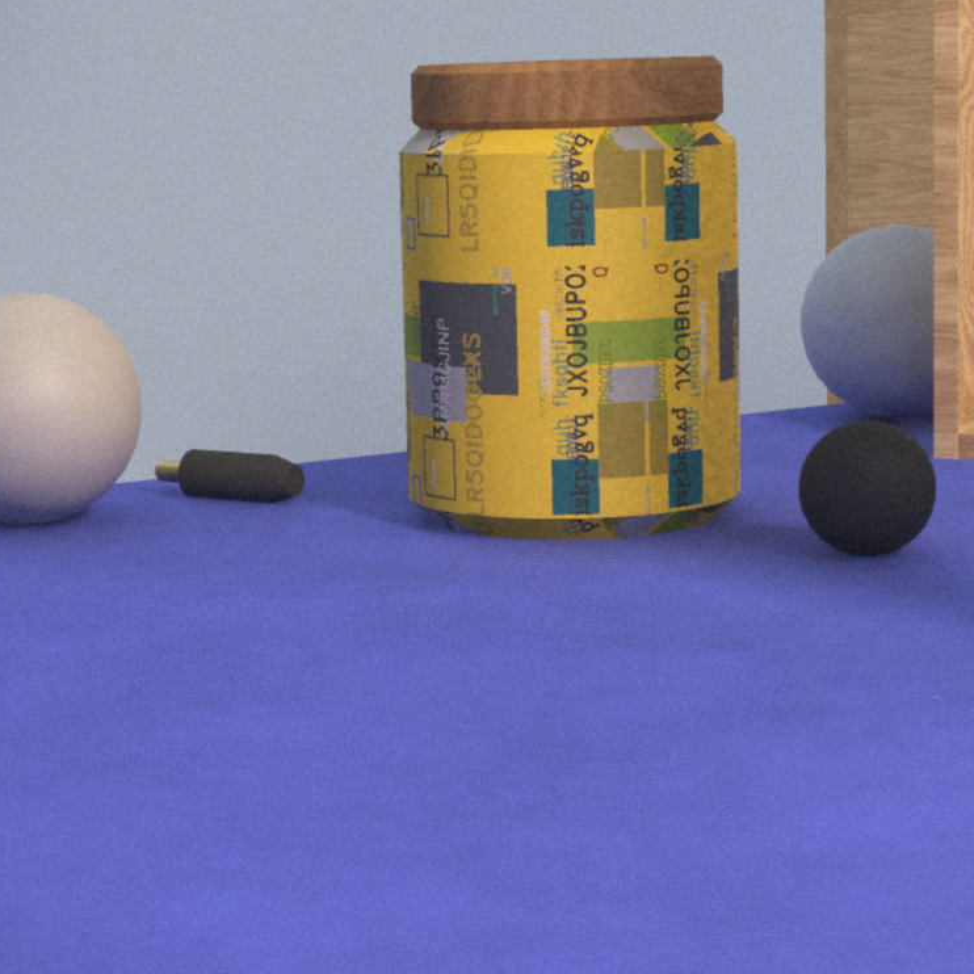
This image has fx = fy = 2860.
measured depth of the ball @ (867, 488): 61 centimeters
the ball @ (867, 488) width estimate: 2.9 centimeters
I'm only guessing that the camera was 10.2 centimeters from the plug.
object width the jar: 7.8 centimeters
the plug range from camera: 72.4 centimeters
